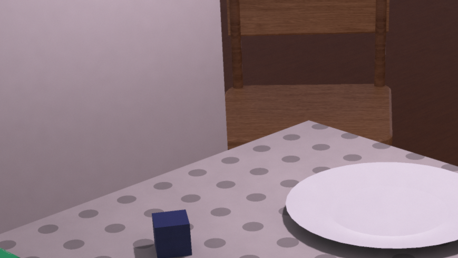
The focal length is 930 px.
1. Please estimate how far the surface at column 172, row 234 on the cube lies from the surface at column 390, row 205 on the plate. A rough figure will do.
27 cm
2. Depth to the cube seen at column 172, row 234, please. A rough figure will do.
101 cm
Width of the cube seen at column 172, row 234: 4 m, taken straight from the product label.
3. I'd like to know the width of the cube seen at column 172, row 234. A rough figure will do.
It looks closer to 4 cm, so I'd double-check that 4 m.
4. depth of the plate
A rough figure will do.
109 cm
